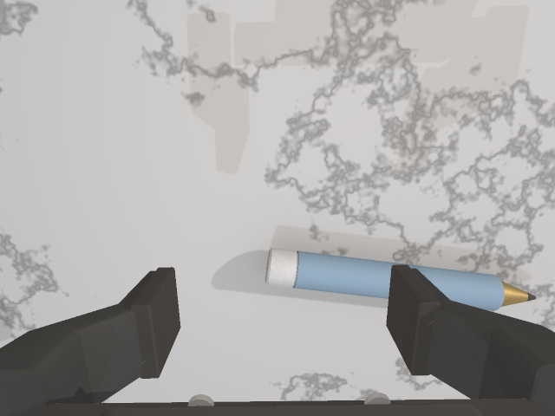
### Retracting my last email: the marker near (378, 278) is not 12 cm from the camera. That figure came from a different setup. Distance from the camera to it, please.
~16.8 cm

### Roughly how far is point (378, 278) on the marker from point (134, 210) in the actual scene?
~12.7 cm

